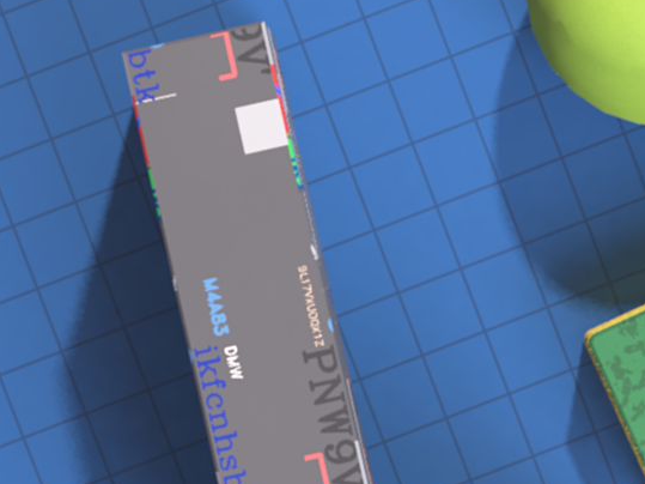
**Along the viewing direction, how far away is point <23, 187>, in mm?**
1048 millimeters

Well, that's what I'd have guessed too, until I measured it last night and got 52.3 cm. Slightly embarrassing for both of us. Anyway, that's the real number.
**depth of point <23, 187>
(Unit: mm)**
523 millimeters

